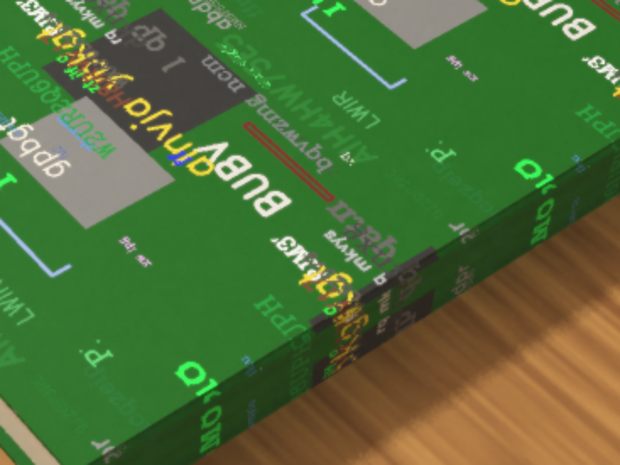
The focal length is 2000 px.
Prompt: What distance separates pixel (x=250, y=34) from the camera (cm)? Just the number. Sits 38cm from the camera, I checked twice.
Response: 38

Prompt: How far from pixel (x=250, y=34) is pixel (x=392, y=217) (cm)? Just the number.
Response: 5.2

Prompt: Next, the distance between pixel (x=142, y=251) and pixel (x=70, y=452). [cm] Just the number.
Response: 4.4

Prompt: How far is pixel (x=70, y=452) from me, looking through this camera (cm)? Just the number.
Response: 31.2

